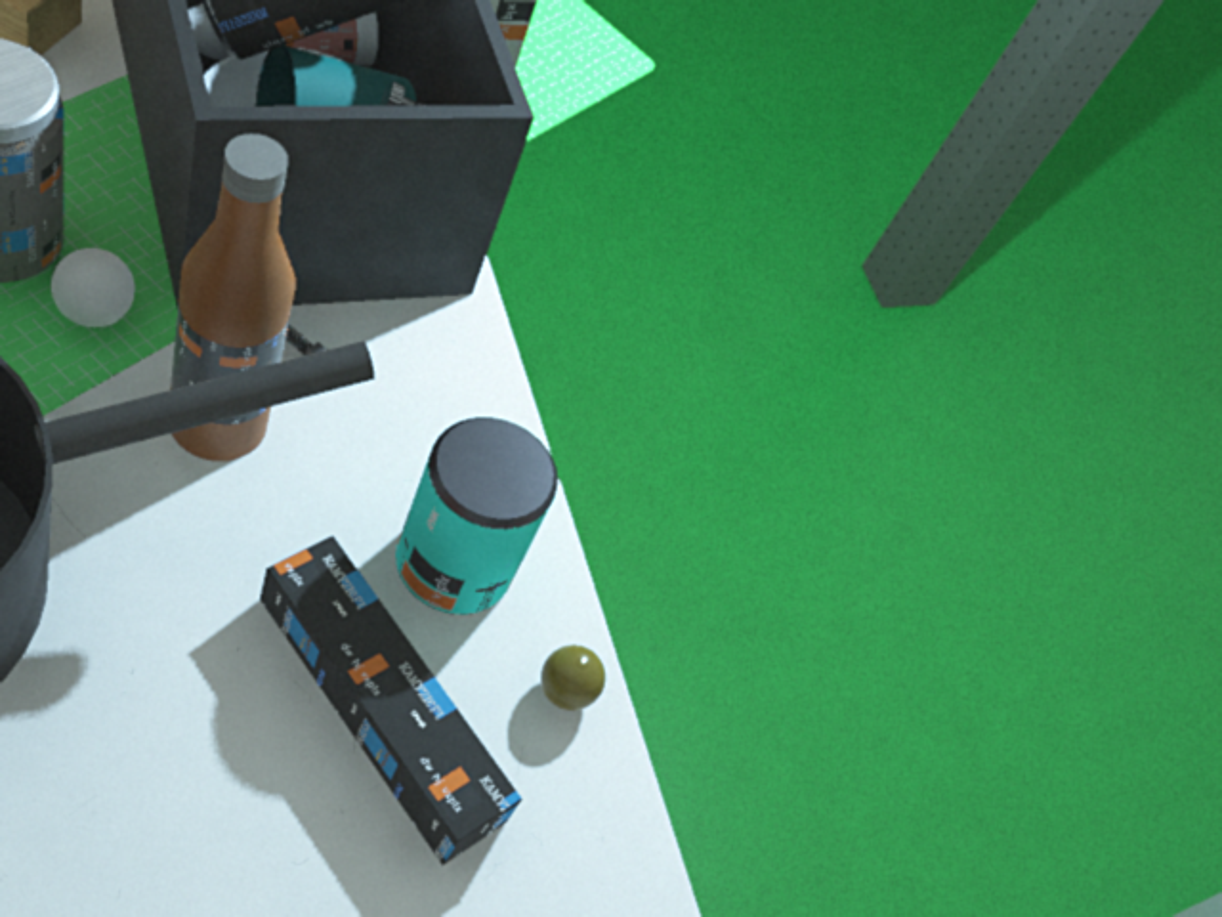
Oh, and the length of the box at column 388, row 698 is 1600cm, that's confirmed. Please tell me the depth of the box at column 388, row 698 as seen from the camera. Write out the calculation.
1600cm can't be right, so I'll go by the picture.
Physical size ≈ 18.8 cm
Endpoints: (293, 556), (484, 835)
Size in the image = √((484 - 293)² + (835 - 556)²) = 338 px
Focal length ≈ 1450 px
Distance = focal length × physical size / size in the image = 1450 × 18.8 / 338 = 80.7 cm
